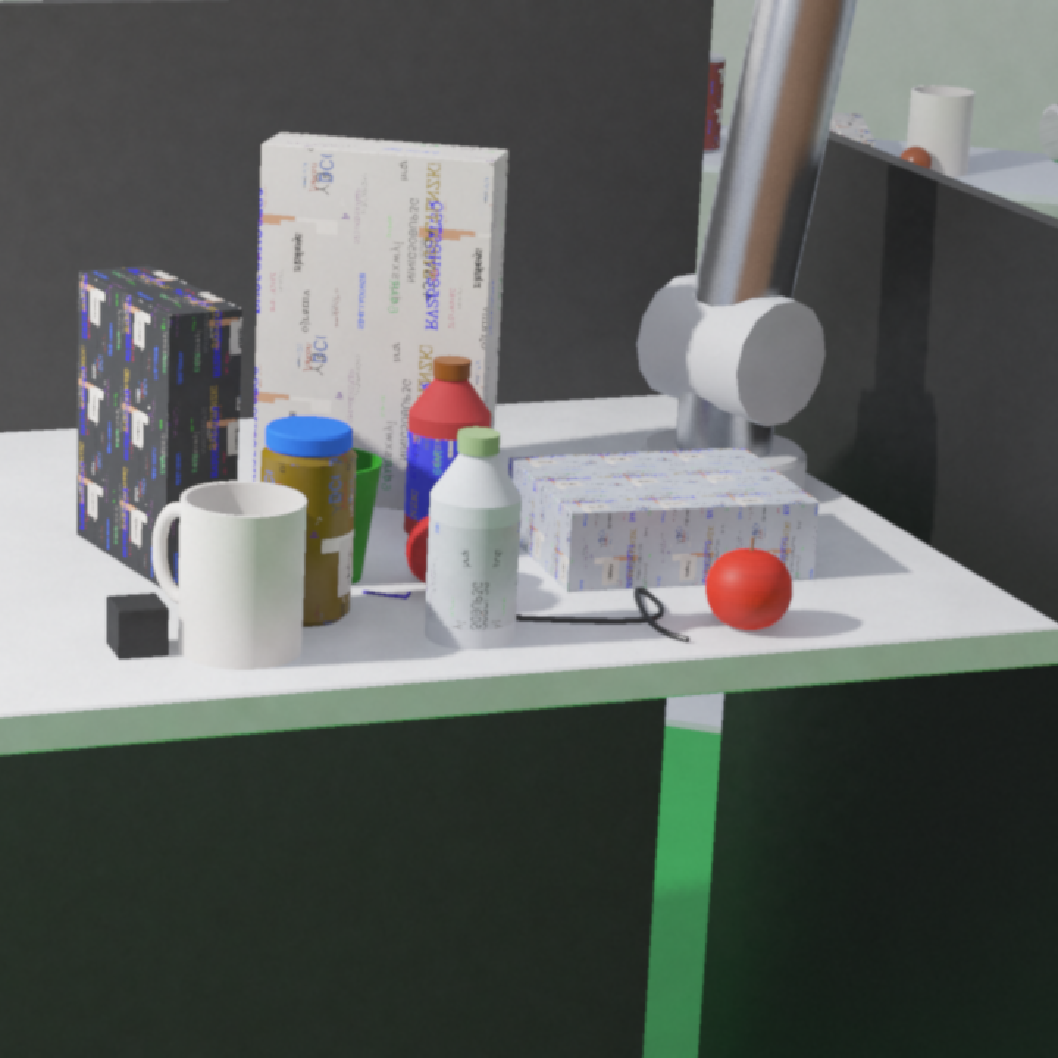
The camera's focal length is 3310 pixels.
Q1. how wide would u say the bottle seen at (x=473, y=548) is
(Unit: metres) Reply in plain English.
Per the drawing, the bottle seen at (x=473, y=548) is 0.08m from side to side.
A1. 0.08m

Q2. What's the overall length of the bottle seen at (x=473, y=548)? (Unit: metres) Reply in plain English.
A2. It's 0.2m long.

